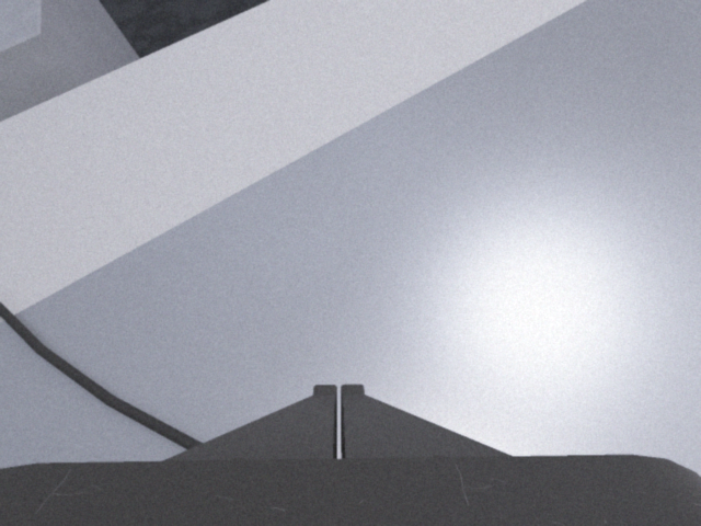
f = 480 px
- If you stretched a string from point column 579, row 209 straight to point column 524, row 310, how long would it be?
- 49 millimeters
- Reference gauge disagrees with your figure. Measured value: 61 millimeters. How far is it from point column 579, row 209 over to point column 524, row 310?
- 61 millimeters
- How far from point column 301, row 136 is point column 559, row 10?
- 183 millimeters
